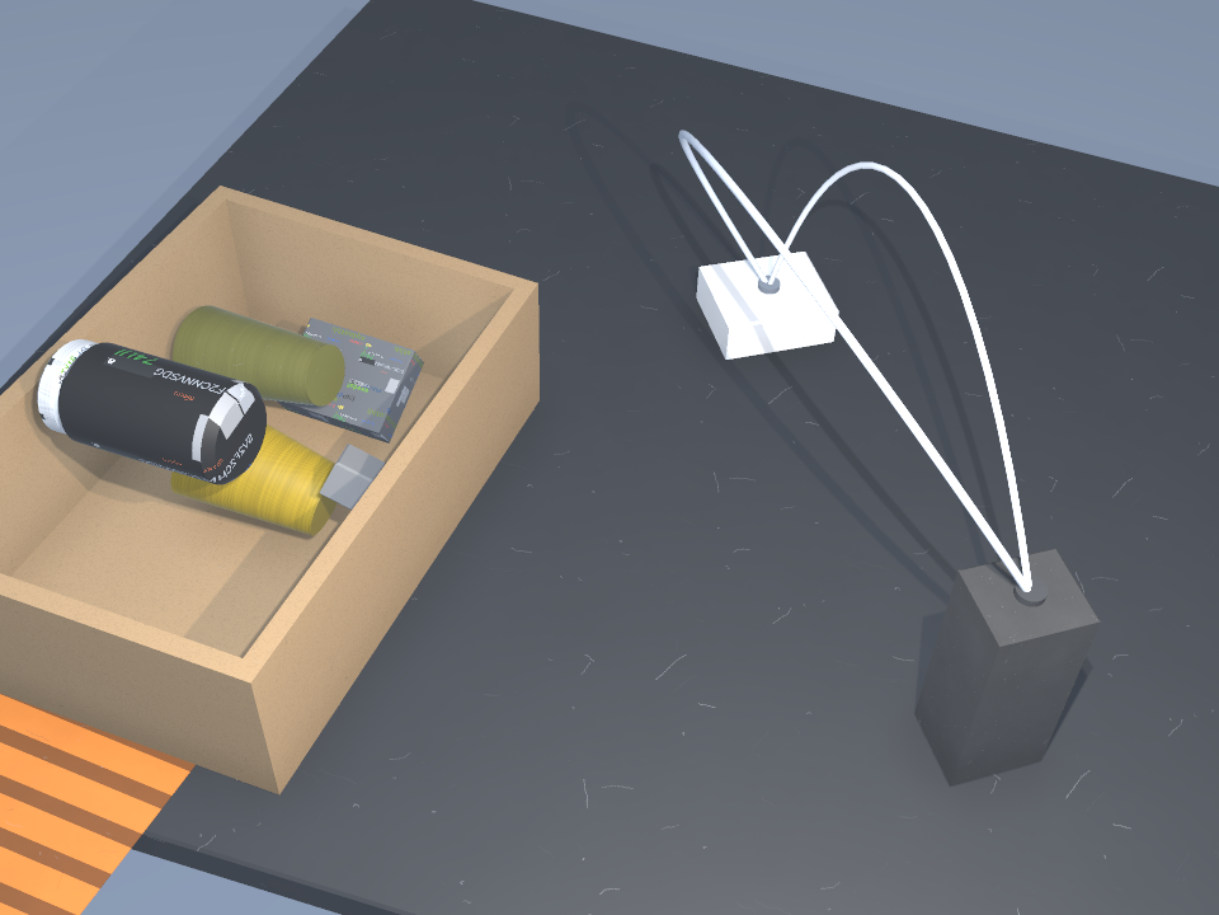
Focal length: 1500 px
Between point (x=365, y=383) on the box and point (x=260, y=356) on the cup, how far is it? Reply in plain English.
They're about 0.076 m apart.
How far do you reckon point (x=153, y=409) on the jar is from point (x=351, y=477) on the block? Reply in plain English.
It comes to 0.128 m.
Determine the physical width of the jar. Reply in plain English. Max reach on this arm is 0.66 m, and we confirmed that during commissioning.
Around 0.065 m across.
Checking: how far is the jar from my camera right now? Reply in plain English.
Close to 0.935 m.
